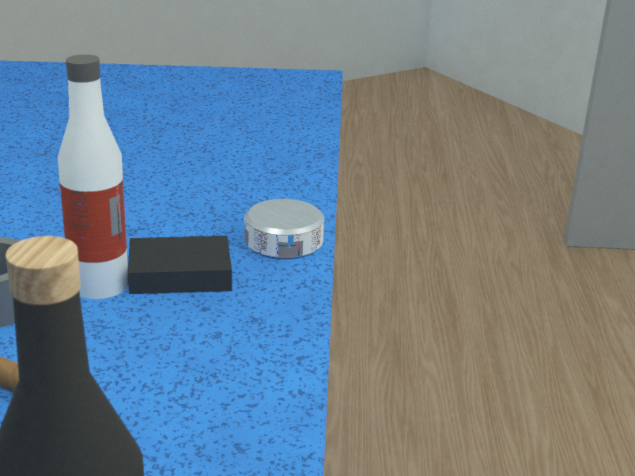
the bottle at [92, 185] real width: 5.8 centimeters
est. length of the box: 10.1 centimeters
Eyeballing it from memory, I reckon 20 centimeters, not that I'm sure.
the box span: 10.1 centimeters
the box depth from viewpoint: 100.2 centimeters
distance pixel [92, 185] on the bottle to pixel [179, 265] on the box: 12.5 centimeters
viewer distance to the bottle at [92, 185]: 93.8 centimeters
